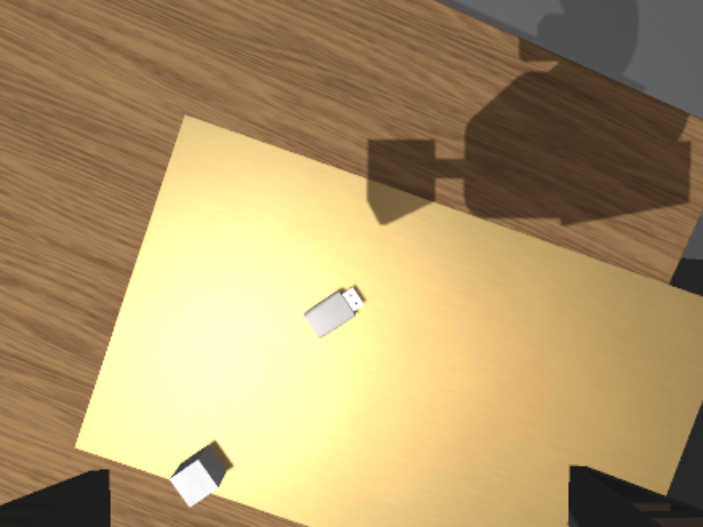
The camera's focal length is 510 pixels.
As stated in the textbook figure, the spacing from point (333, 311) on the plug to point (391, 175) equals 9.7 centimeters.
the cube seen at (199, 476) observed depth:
32.2 centimeters
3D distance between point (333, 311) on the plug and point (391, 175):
9.7 centimeters
